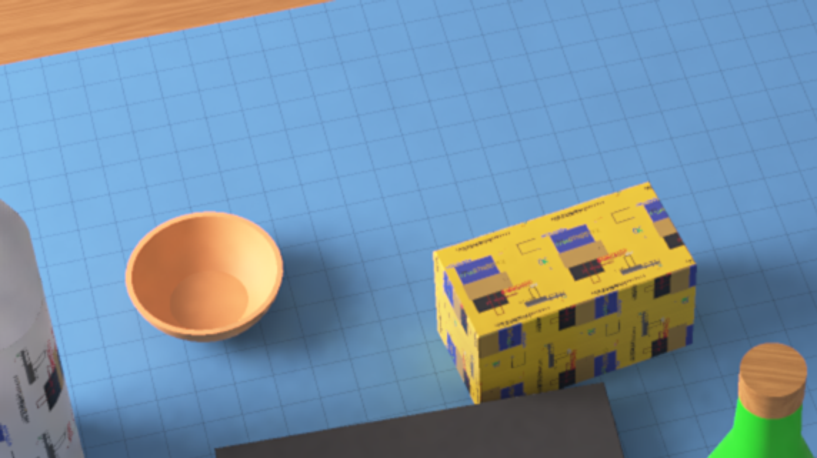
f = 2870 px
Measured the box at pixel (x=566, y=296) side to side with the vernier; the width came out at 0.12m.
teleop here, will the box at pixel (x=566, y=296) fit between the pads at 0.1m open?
No
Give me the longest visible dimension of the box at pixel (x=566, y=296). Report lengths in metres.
0.19
